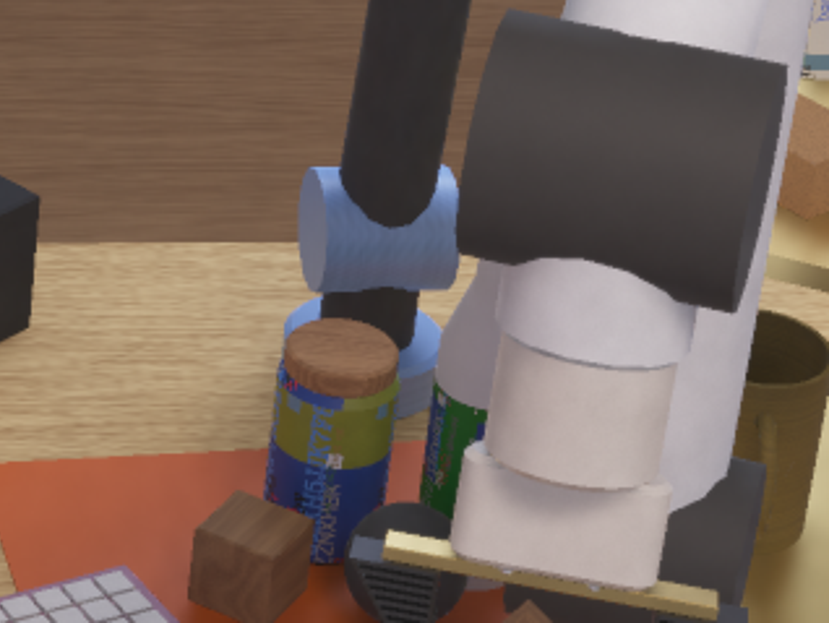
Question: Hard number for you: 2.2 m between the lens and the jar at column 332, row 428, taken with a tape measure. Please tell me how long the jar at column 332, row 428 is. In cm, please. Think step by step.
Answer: Distance from the camera ≈ 220.0 cm (given)
Edge pixels: (315, 564), (346, 318)
Size in pixels = √((346 - 315)² + (564 - 318)²) = 248 px
Focal length ≈ 4070 px
Actual size = distance from the camera × size in pixels / focal length = 220.0 × 248 / 4070 = 13.4 cm
